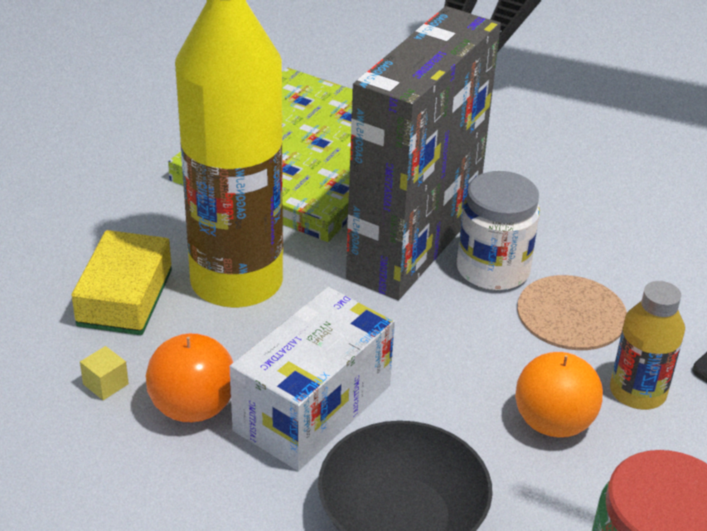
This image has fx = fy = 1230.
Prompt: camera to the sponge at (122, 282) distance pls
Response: 109 cm

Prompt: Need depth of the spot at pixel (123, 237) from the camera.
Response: 114 cm

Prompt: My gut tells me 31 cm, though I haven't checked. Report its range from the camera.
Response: 114 cm

